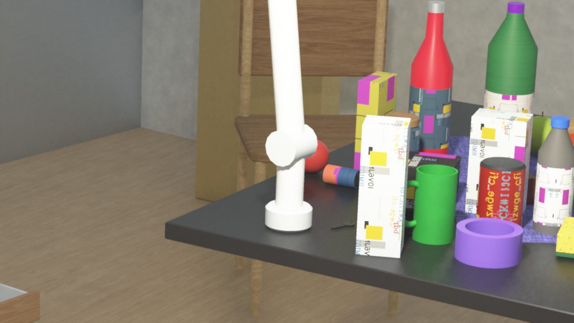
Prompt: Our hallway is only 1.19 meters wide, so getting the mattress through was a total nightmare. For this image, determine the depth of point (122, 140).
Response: about 6.47 meters

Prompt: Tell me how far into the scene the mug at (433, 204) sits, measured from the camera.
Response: about 2.74 meters

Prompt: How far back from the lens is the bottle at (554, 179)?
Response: about 2.81 meters

